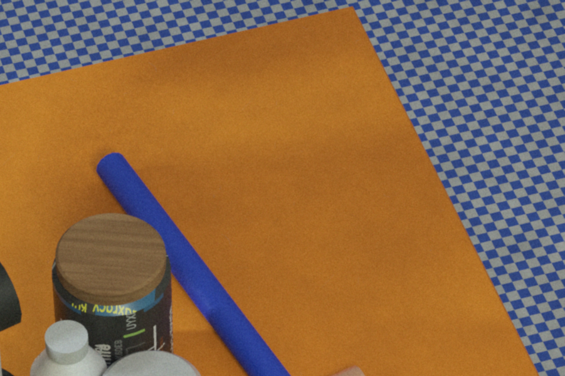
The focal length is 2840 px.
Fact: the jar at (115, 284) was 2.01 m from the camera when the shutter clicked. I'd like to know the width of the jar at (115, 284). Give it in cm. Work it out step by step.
Distance from the camera = 201.0 cm, as given
Endpoints: (53, 294), (171, 286)
Size in pixels = sqrt((171 - 53)^2 + (294 - 286)^2) = 118 px
Real size = distance from the camera * size in pixels / focal length = 201.0 * 118 / 2840 = 8.4 cm
